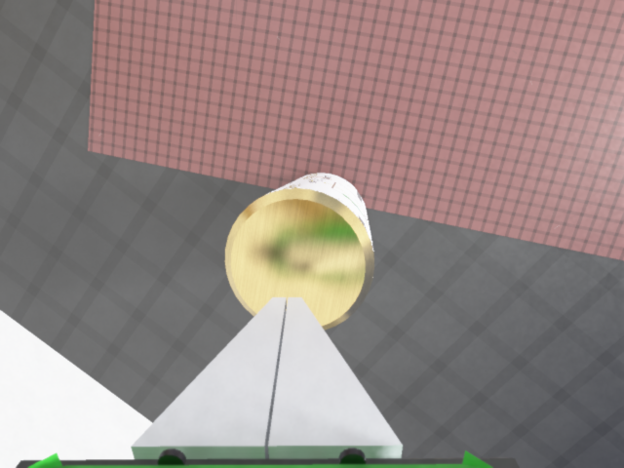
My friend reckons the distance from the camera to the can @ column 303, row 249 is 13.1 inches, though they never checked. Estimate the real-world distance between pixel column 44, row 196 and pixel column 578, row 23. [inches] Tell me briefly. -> Between pixel column 44, row 196 and pixel column 578, row 23, the distance is 15.8 inches.
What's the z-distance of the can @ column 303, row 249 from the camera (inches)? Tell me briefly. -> Measured from the camera, the can @ column 303, row 249 is 6.2 inches away.
